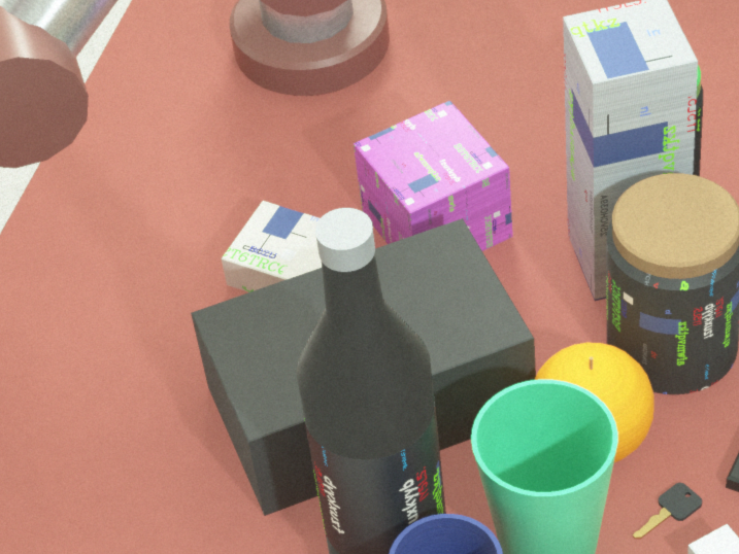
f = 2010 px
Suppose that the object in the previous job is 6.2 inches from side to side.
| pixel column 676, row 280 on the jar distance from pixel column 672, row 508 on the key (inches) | 5.8 |
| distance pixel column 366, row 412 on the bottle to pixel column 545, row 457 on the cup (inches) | 7.4 |
